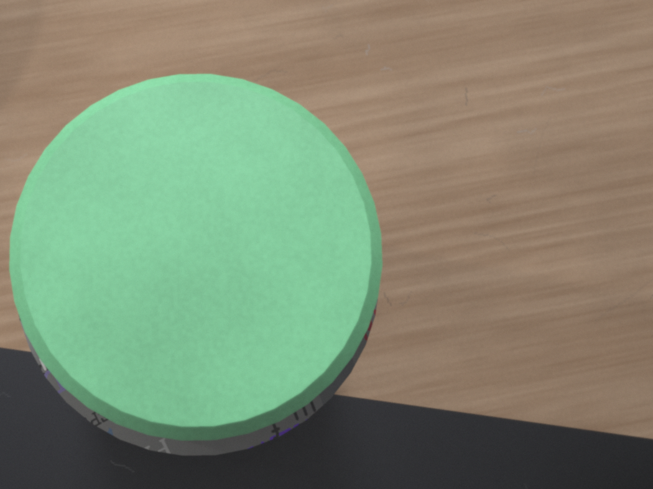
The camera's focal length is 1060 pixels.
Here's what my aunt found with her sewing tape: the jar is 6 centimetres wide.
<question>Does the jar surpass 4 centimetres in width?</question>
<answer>Yep.</answer>
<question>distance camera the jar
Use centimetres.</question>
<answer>Approx. 17 centimetres.</answer>
